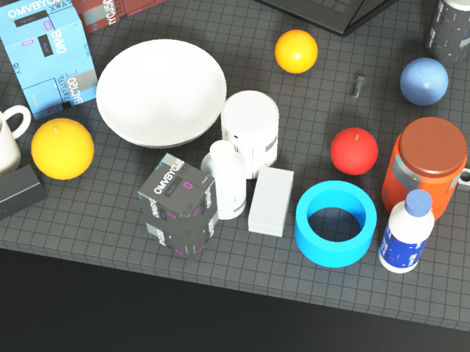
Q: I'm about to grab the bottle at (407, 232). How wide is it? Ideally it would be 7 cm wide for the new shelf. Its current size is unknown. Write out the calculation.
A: Distance: about 96.9 cm
Opposite edges: (388, 224), (428, 237)
Span in the image = sqrt((428 - 388)^2 + (237 - 224)^2) = 42 px
Focal length: about 810 px
Actual span = distance * span in the image / focal length = 96.9 * 42 / 810 = 5.0 cm
